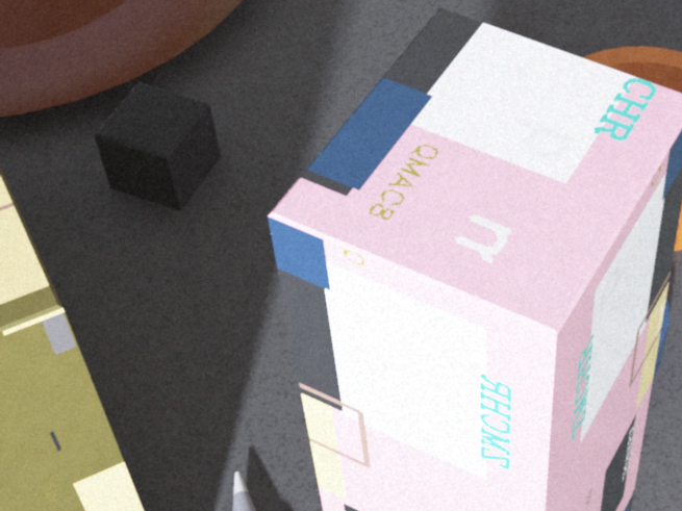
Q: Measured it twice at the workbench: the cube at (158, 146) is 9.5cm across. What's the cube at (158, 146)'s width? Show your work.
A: Actual size: about 9.5 cm (your figure)
Answer: 9.5 cm
